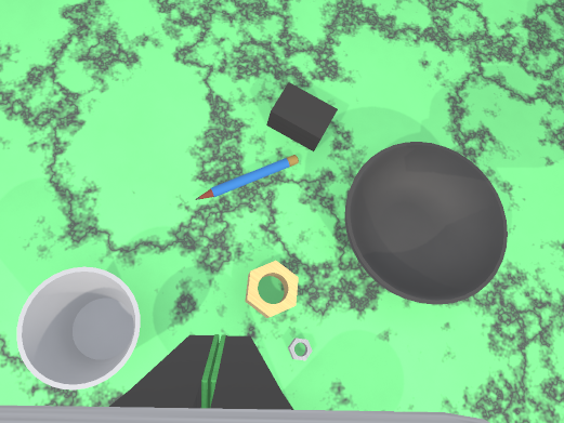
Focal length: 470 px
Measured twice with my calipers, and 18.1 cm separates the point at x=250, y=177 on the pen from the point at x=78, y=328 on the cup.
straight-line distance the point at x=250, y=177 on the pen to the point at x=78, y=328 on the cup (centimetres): 18.1
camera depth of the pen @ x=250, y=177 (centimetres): 40.1
